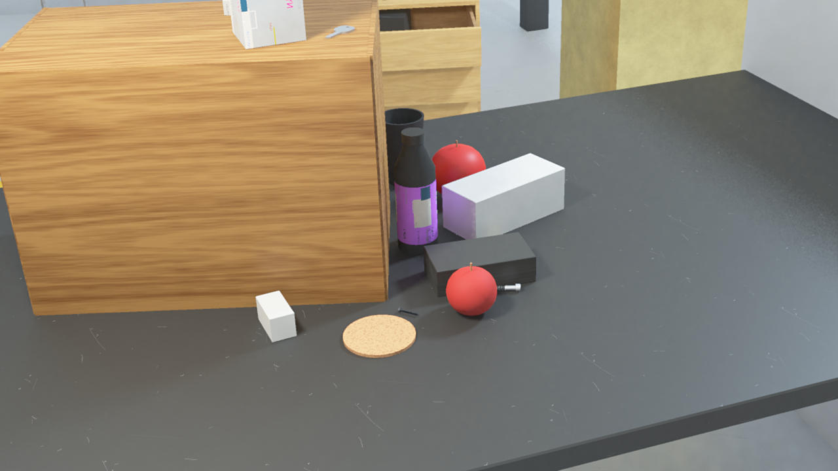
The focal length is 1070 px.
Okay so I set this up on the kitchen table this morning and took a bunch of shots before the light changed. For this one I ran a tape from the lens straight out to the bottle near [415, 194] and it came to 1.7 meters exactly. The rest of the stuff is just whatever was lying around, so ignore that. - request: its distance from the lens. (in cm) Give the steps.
Depth = 170.0 cm (as stated)
No estimate is needed, so the answer is 170.0 cm.
